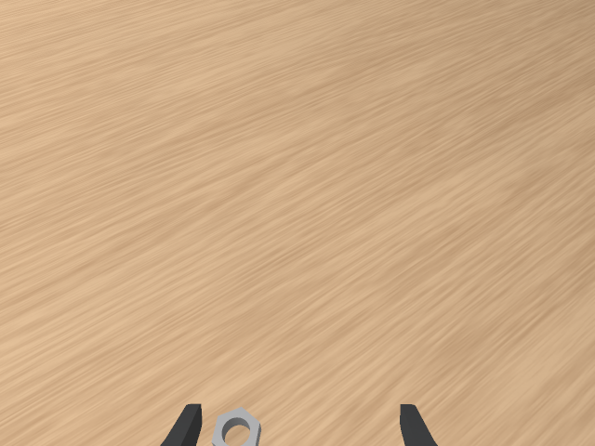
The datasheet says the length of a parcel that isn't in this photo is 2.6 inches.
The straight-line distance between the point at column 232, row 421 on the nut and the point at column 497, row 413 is 3.2 inches.
